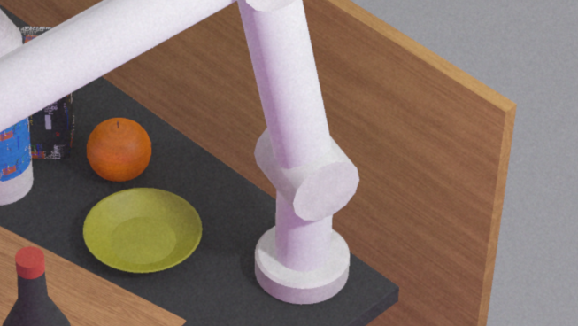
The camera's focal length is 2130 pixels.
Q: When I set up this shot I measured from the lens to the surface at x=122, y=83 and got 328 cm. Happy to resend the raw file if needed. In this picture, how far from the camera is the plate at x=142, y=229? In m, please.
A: 2.75
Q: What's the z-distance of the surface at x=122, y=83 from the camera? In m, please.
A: 3.28
